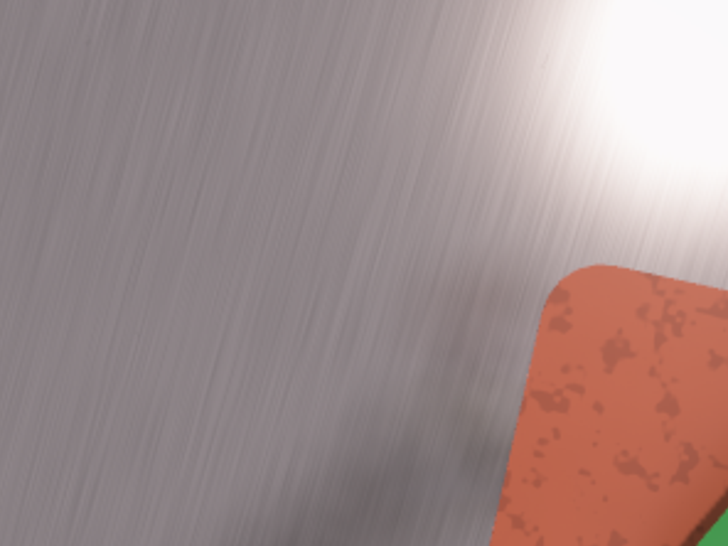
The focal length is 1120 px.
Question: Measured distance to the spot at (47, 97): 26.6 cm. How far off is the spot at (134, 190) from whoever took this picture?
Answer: 26.3 cm

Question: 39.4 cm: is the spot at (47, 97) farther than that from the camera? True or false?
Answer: false

